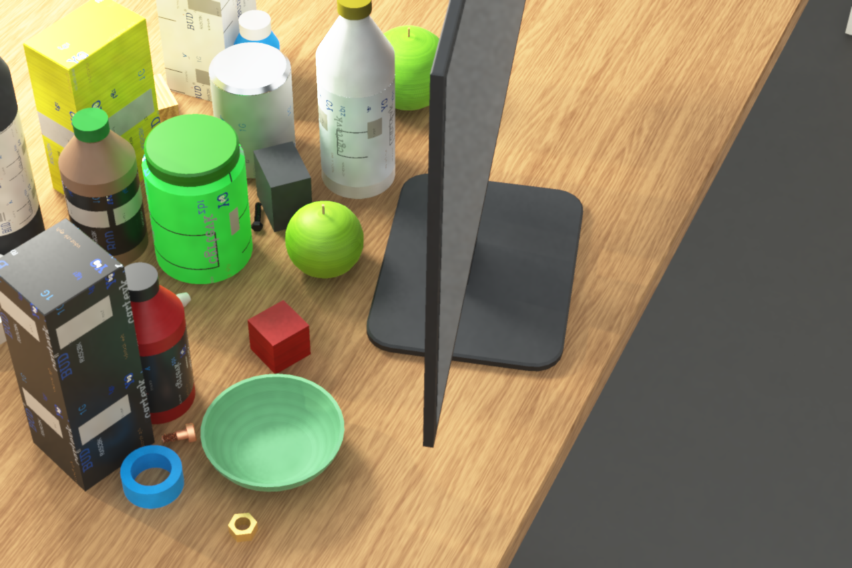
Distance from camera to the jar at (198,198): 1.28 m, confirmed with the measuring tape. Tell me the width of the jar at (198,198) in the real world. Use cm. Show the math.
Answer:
Distance from the camera ≈ 128.0 cm (from the question)
Edges: (148, 205), (247, 191)
Span in pixels = √((247 - 148)² + (205 - 191)²) = 100 px
Focal length ≈ 1630 px
Actual span = distance from the camera × span in pixels / focal length = 128.0 × 100 / 1630 = 7.9 cm
